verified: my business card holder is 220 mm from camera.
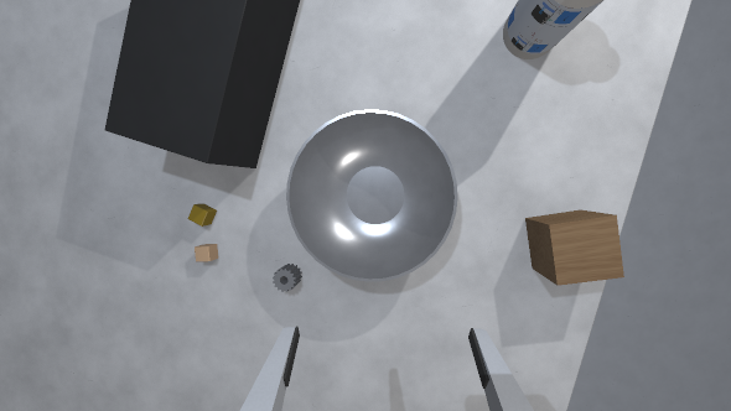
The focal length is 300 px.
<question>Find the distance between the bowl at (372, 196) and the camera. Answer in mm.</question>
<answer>About 352 mm.</answer>
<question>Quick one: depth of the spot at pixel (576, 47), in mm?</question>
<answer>About 316 mm.</answer>
